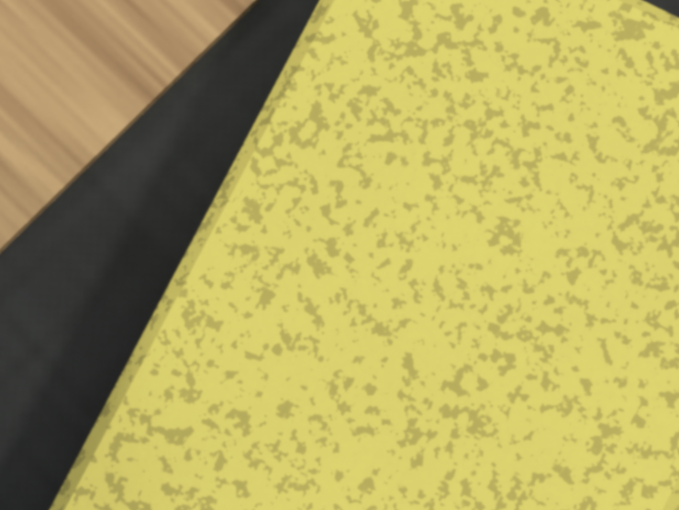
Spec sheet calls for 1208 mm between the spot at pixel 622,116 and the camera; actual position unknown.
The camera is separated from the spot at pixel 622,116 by 556 mm.
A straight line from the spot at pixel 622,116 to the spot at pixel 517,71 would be 15 mm long.
